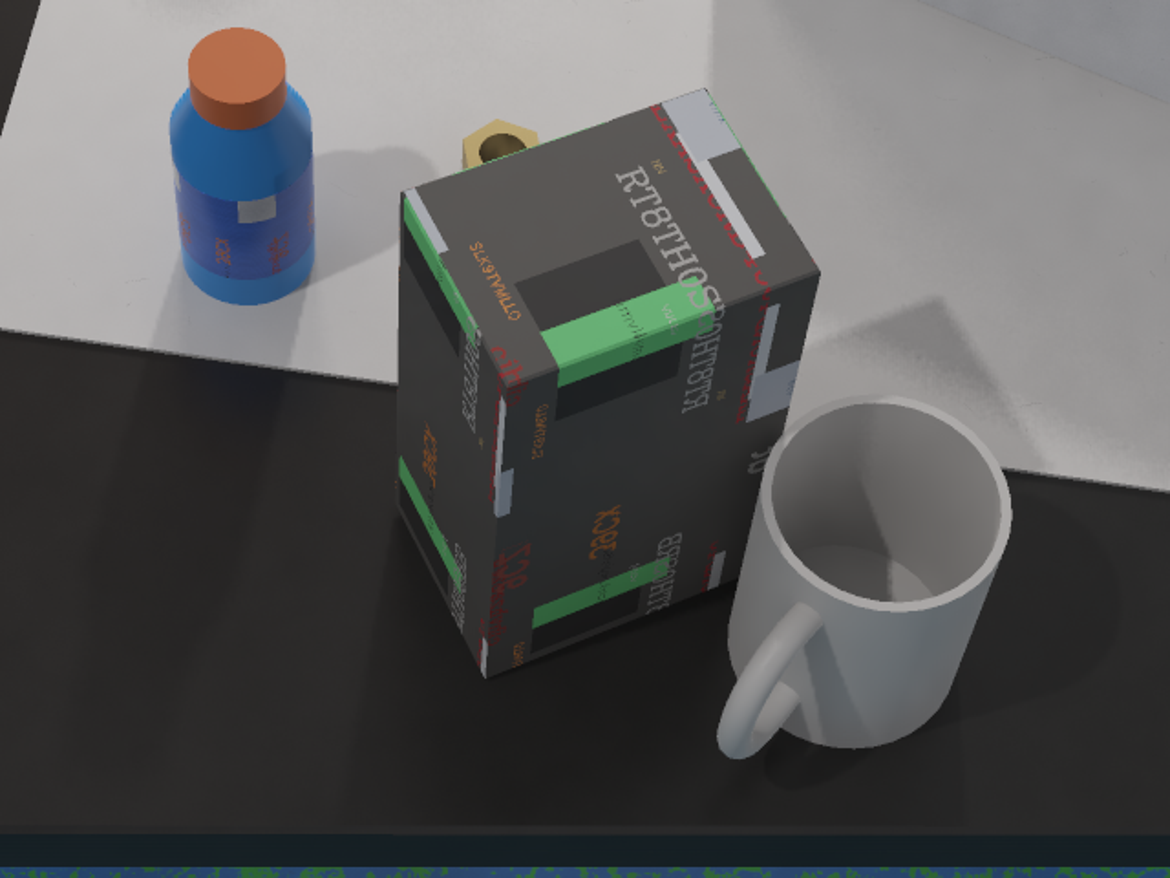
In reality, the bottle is 44 mm wide.
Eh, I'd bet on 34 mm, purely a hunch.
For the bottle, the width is 44 mm.
